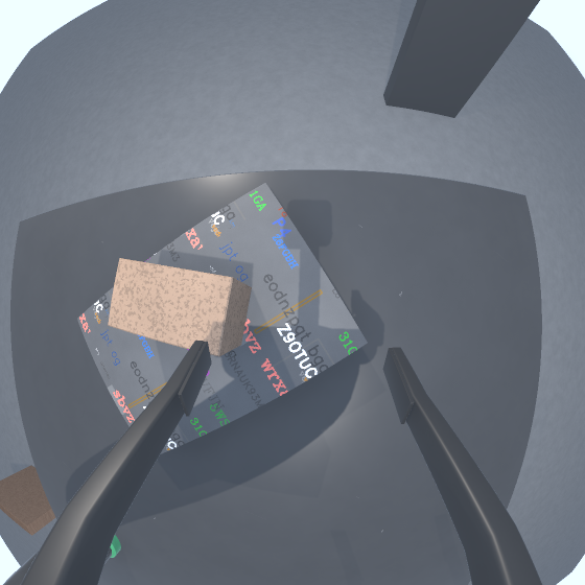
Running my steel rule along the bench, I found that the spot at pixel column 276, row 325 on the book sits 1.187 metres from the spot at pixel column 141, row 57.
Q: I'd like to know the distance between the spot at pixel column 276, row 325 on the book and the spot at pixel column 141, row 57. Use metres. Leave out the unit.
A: 1.187
